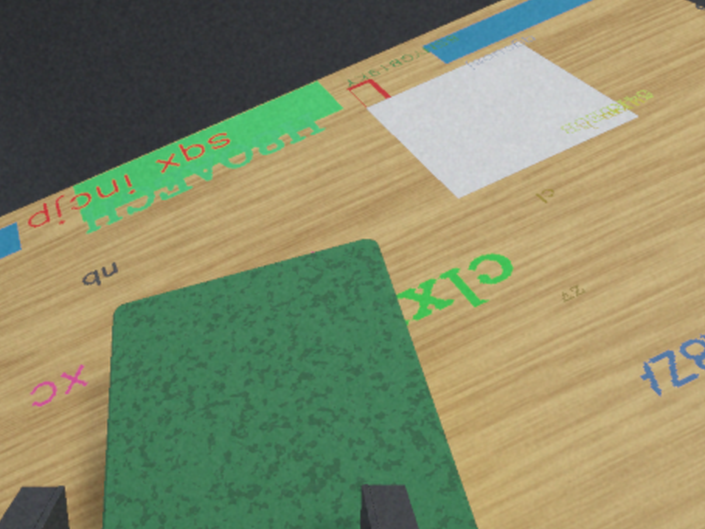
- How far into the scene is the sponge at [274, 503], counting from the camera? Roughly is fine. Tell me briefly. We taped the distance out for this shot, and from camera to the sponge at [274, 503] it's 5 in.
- Based on your figure, 5 in.
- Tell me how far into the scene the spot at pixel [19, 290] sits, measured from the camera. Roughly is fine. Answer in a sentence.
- The depth is 10 in.
